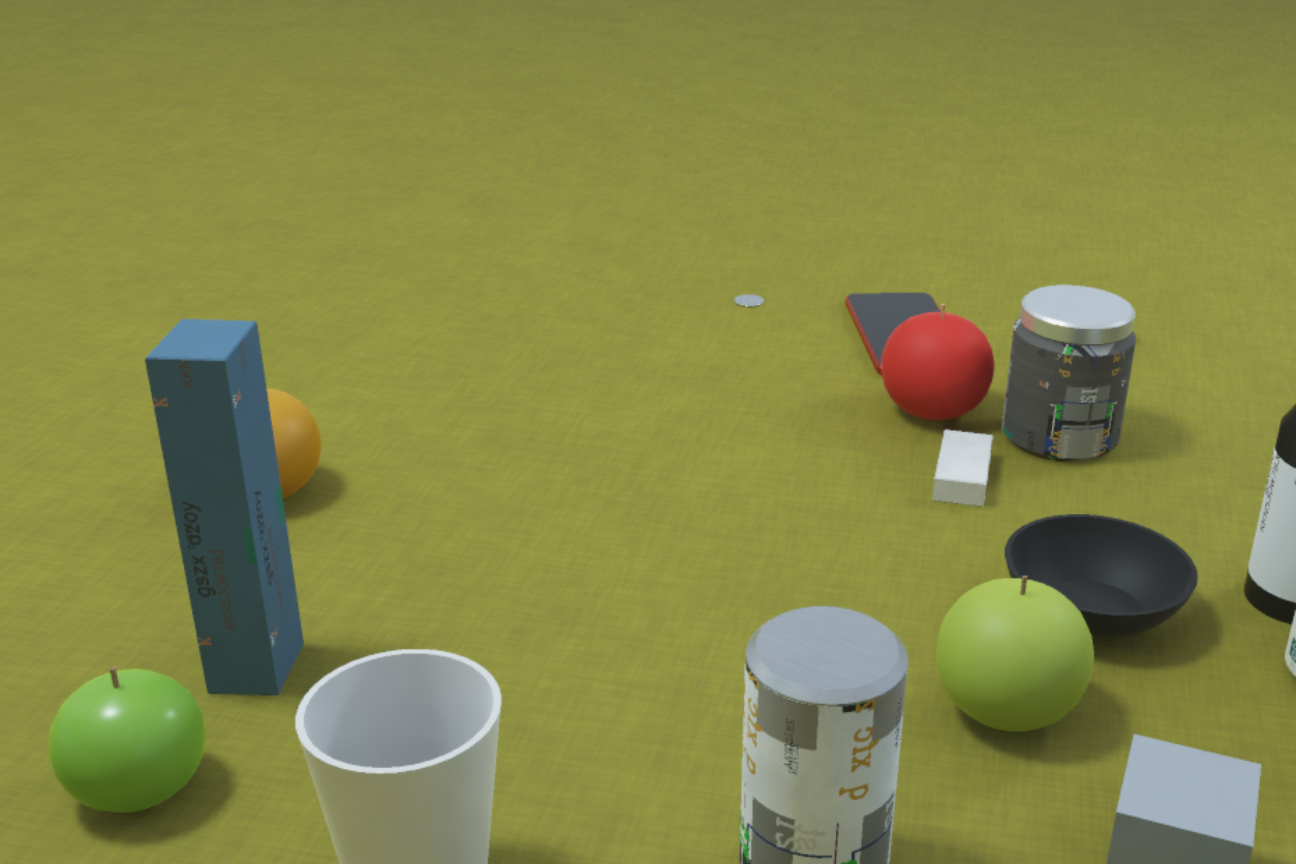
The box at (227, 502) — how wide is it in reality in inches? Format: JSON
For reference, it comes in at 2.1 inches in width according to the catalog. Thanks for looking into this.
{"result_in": 2.1}
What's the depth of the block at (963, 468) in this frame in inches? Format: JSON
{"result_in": 38.2}
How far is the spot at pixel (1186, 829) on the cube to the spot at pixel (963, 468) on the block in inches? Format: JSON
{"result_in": 15.5}
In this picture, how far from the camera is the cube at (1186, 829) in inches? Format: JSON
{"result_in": 24}
